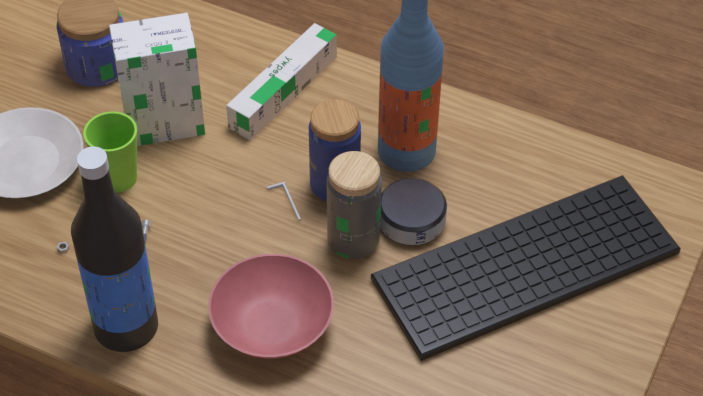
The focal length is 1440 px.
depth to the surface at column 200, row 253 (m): 1.8
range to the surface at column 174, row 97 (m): 1.8
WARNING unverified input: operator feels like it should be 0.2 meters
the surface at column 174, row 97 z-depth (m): 1.8
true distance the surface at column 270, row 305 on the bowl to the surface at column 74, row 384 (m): 0.9
